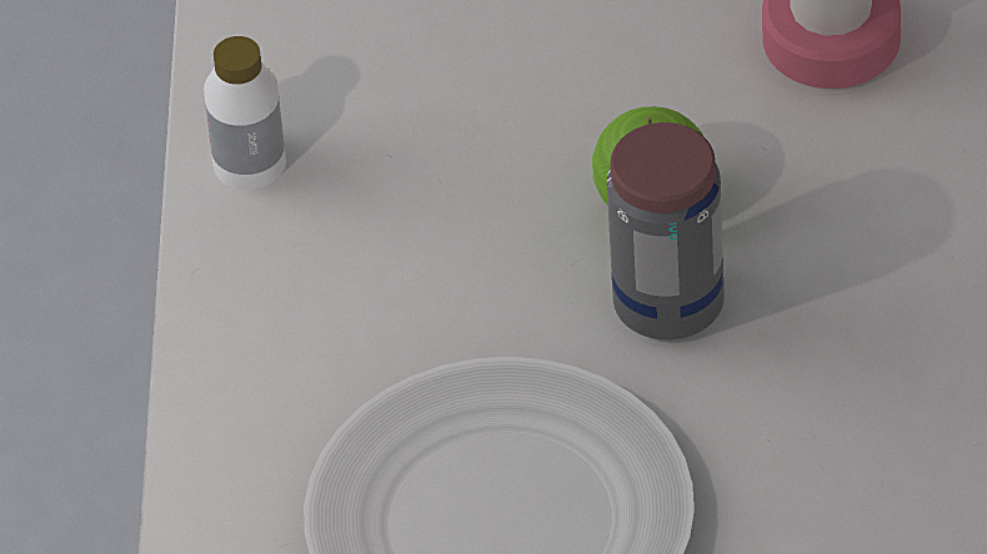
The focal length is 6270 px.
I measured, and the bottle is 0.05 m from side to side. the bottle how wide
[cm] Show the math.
True size ≈ 5.0 cm (your figure)
Answer: 5.0 cm
